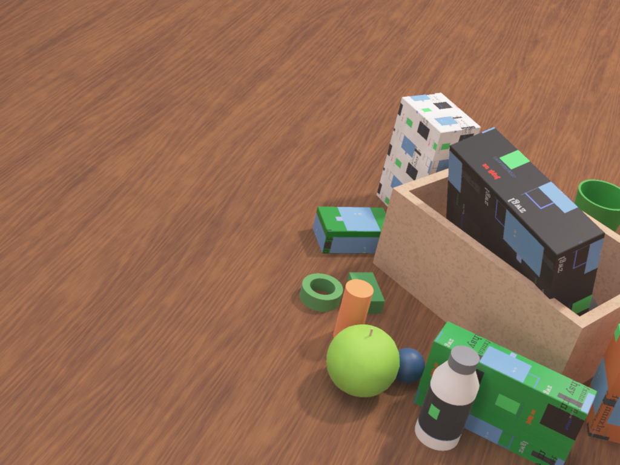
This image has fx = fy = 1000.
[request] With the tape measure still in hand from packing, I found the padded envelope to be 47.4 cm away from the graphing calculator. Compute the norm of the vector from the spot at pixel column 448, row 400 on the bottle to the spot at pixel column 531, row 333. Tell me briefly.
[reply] ~17.2 cm
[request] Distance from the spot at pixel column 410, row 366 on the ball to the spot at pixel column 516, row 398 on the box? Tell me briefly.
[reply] I get 12.8 cm.
